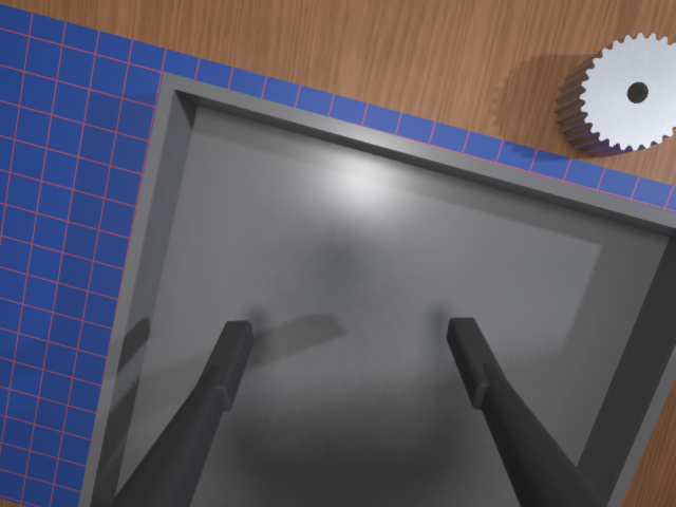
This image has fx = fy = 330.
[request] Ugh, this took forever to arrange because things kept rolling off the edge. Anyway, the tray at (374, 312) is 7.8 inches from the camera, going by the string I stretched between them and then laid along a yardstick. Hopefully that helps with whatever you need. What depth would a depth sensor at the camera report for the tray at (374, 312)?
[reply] 7.8 inches
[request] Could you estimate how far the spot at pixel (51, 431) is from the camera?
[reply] 8.7 inches
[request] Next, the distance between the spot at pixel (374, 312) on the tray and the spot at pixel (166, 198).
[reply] 5.3 inches
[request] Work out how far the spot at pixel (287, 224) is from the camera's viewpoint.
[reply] 7.6 inches
